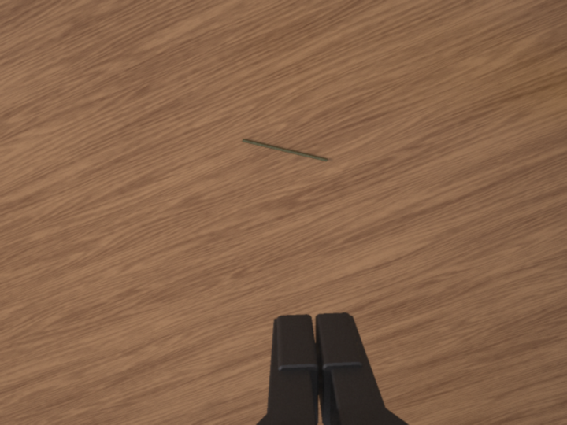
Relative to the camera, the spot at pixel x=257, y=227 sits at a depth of 39.6 cm.
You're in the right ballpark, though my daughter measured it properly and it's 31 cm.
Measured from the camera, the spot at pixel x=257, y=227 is 31 cm away.
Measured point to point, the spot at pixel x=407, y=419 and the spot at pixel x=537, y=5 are 33.6 cm apart.
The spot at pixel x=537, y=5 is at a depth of 25.6 cm.
